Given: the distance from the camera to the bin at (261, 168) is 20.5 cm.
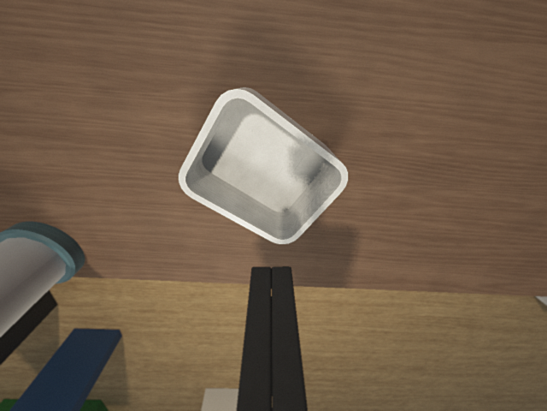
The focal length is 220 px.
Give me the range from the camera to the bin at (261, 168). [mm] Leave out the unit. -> 205
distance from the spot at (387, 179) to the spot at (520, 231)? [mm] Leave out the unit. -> 185
